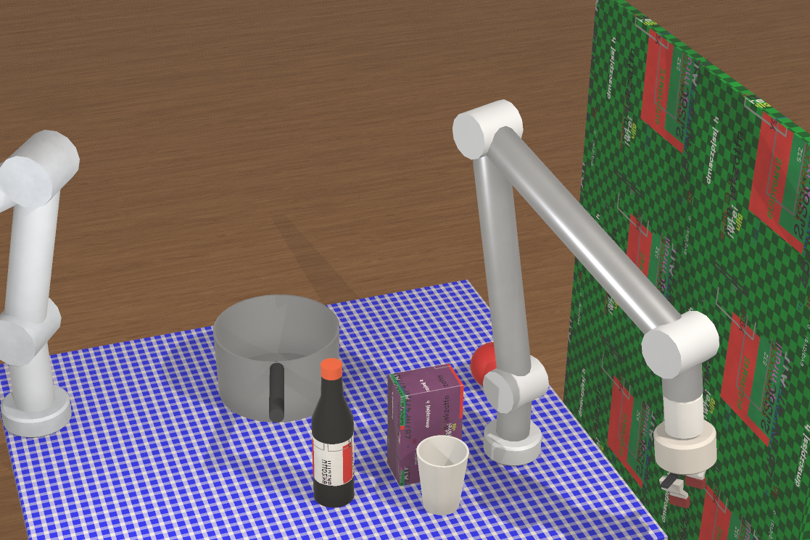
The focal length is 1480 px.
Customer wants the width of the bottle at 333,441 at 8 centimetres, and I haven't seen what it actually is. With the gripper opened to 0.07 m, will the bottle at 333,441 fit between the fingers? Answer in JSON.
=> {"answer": true}
